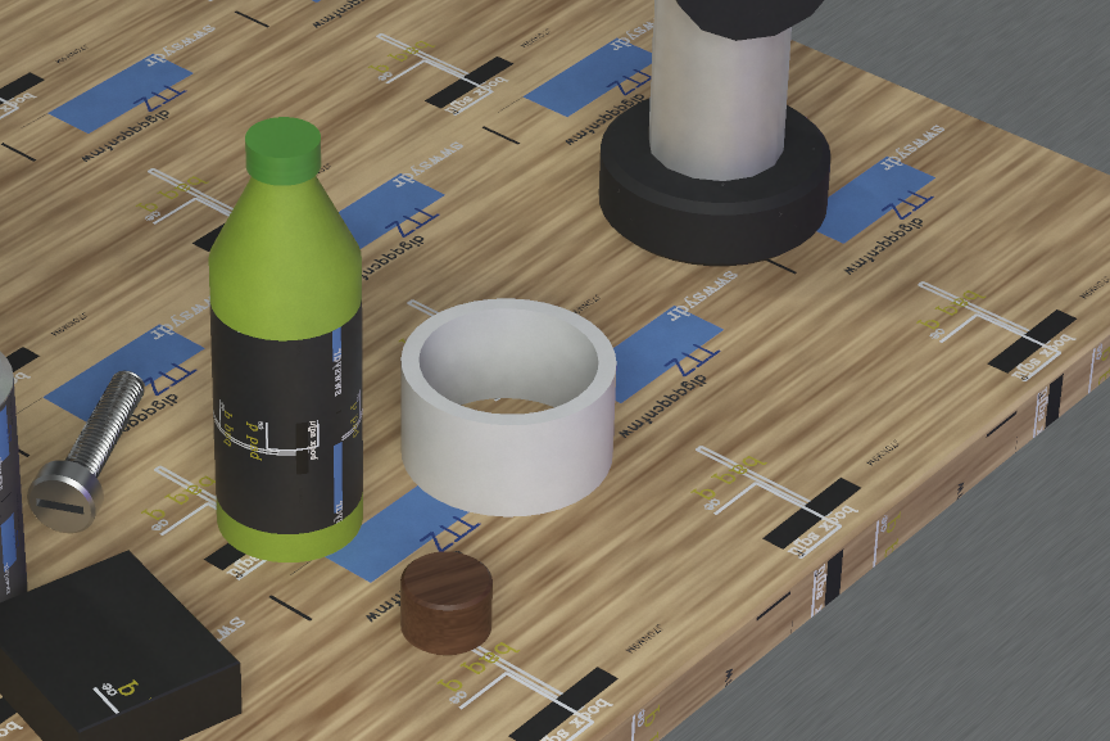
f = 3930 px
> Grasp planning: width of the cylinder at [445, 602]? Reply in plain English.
I'd say 0.04 meters.
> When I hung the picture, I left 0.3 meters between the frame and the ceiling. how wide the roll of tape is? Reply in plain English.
I'd say 0.09 meters.
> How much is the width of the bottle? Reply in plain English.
0.06 meters wide.
